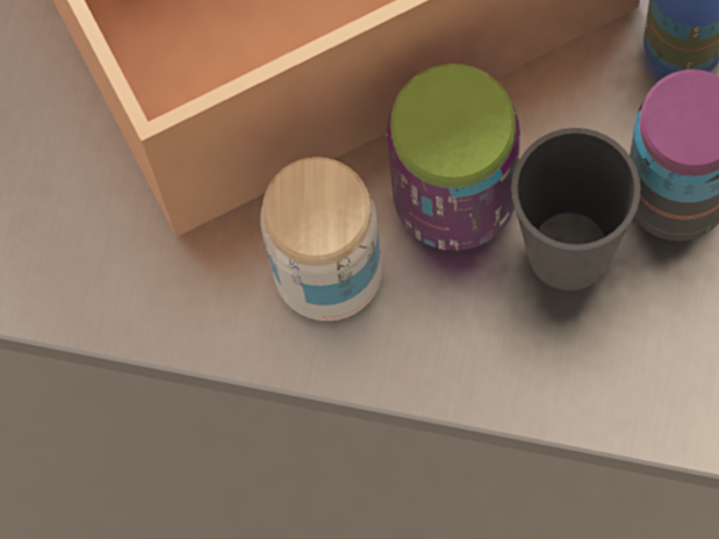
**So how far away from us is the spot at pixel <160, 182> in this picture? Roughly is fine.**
152 cm

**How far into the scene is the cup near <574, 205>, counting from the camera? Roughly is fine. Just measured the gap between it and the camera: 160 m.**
I think there's been a mix-up: it looks like 159 cm, not 160 m.

